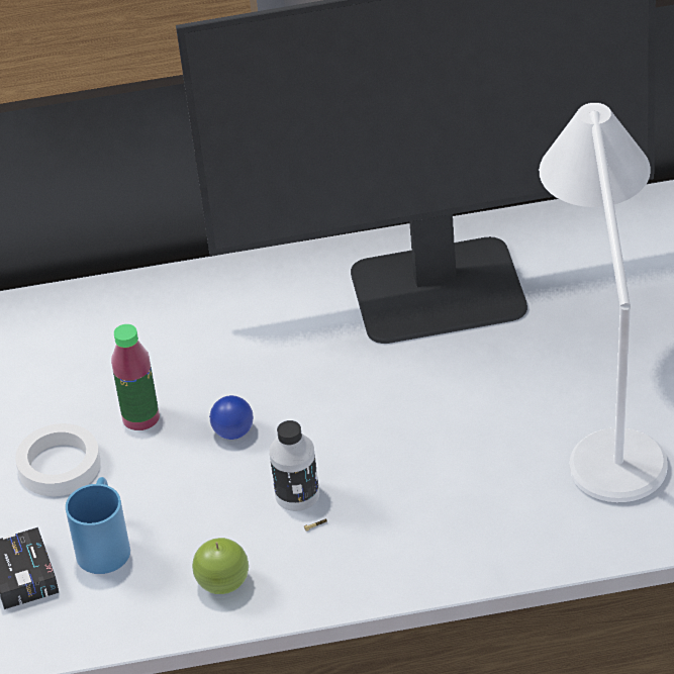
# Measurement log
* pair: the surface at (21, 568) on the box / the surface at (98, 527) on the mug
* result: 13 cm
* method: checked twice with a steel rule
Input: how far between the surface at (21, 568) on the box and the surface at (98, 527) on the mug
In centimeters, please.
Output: 13 cm
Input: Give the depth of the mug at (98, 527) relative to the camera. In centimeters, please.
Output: 347 cm
